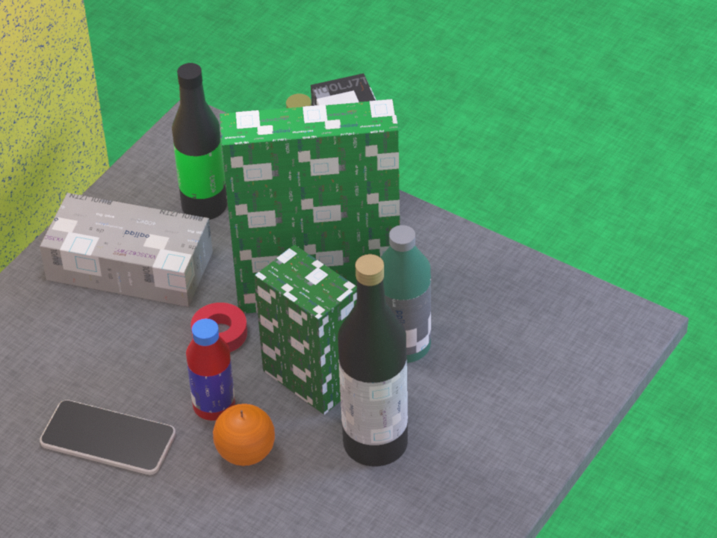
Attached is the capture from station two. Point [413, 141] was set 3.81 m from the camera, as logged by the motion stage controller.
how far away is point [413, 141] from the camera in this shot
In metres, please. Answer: 3.81 metres
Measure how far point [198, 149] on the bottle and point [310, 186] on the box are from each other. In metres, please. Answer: Around 0.23 metres
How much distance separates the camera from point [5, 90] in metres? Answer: Around 2.86 metres
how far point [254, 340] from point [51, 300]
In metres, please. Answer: Around 0.27 metres
